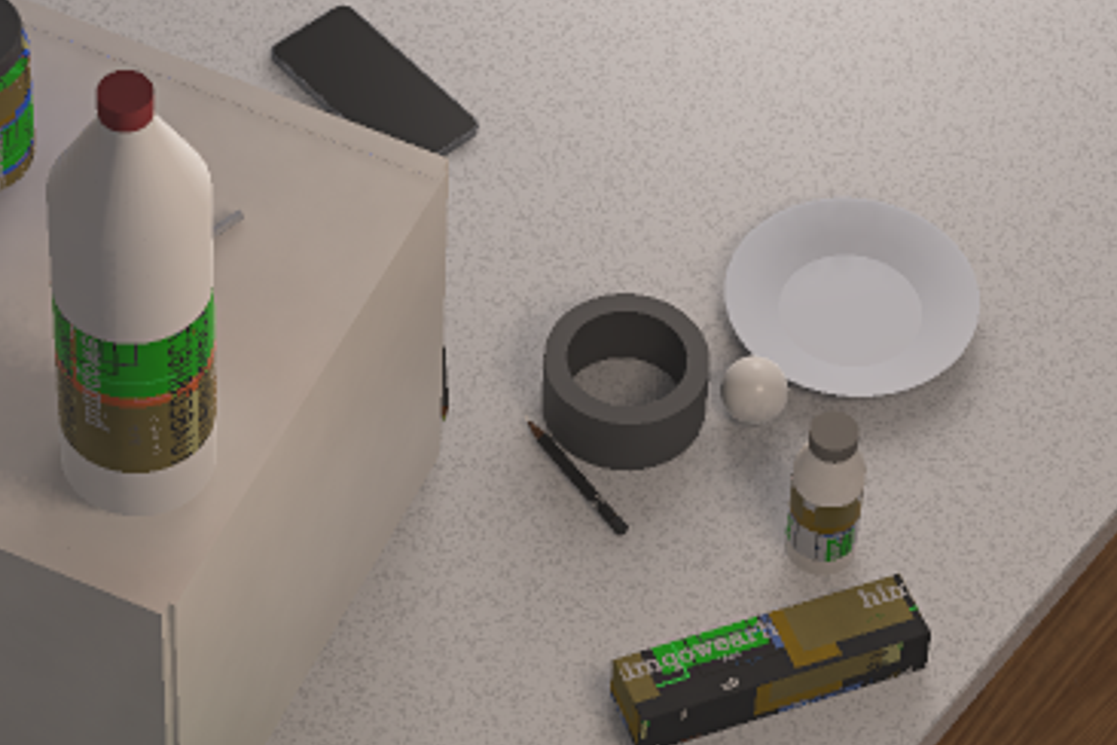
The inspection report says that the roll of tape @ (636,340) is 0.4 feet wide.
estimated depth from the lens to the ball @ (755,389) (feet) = 13.5
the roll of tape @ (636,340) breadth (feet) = 0.4
